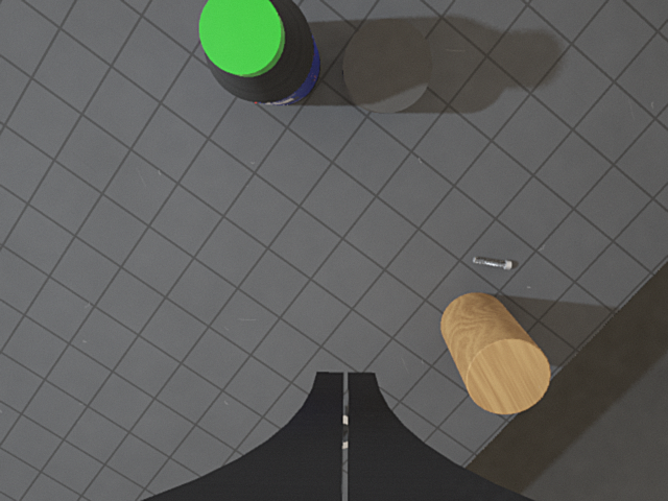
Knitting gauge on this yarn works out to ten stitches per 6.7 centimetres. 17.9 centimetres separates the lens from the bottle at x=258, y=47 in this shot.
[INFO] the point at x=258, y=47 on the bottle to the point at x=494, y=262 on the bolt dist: 21.5 centimetres
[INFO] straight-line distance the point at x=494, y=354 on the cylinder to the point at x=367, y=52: 17.1 centimetres
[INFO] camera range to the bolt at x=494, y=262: 33 centimetres
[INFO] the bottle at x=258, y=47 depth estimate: 17.9 centimetres
